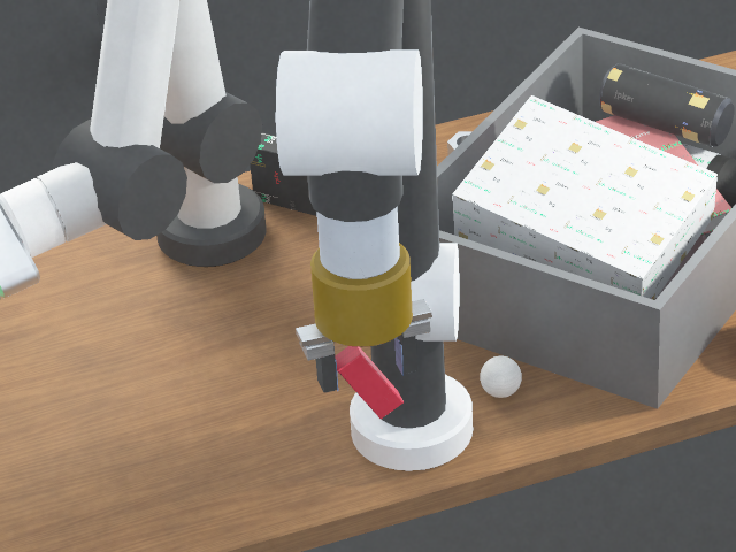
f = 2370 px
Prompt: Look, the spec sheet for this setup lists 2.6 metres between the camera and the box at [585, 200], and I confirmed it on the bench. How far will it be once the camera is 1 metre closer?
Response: That comes to 1.6 metres.

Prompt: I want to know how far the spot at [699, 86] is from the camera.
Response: 2.85 metres.

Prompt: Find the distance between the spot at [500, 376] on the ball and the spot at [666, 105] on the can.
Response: Straight line: 0.43 metres.

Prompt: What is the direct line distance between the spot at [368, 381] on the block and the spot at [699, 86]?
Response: It comes to 0.96 metres.

